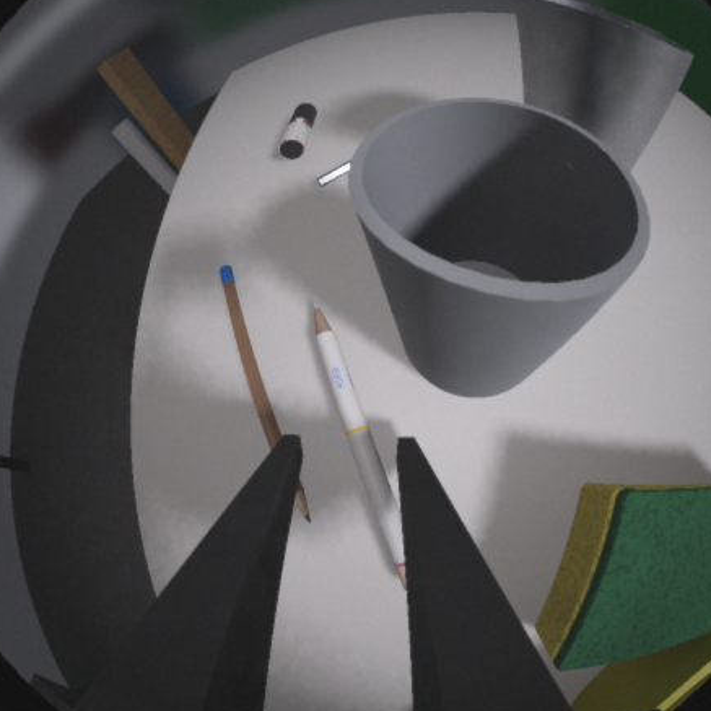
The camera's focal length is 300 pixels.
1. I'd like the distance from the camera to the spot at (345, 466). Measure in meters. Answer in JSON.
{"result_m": 0.119}
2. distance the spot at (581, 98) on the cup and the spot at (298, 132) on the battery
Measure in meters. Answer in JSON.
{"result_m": 0.193}
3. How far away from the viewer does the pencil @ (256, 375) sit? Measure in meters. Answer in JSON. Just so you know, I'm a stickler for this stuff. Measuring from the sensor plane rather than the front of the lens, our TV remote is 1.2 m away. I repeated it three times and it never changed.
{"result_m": 0.136}
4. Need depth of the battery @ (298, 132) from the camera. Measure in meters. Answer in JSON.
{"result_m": 0.181}
